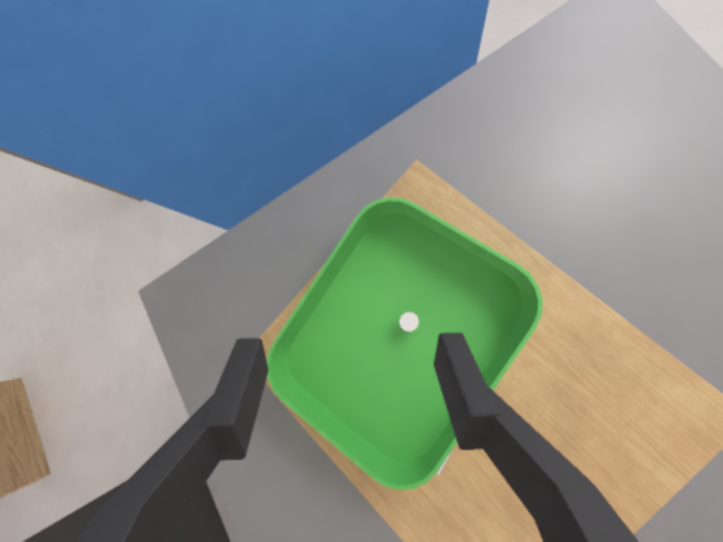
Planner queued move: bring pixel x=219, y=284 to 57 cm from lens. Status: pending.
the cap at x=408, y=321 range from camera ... 39 cm
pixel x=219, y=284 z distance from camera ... 48 cm
